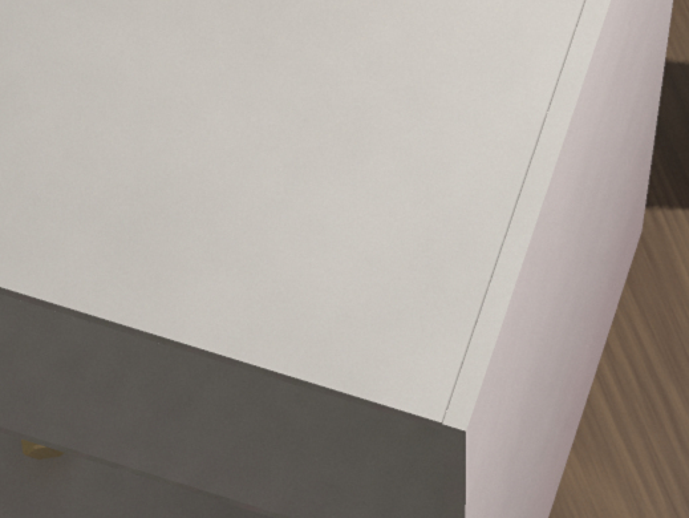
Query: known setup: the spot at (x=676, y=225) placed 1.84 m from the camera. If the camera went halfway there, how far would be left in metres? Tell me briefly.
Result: It works out to 0.92 m.
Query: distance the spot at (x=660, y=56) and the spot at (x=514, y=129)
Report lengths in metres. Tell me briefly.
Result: The spot at (x=660, y=56) and the spot at (x=514, y=129) are 0.35 m apart.
